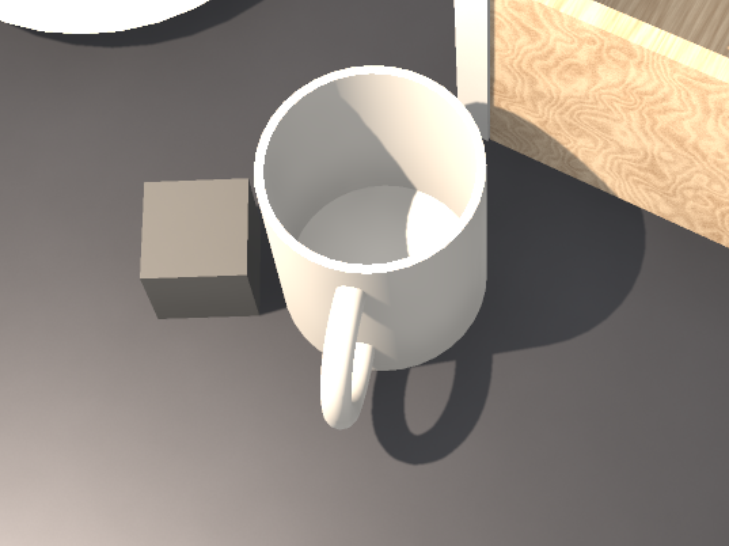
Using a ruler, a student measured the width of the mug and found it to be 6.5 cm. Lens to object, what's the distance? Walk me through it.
Real span = 6.5 cm (as stated)
Endpoints: (276, 267), (485, 210)
Span in the image = √((485 - 276)² + (267 - 210)²) = 217 px
Focal length ≈ 1780 px
Distance = focal length × real span / span in the image = 1780 × 6.5 / 217 = 53.3 cm
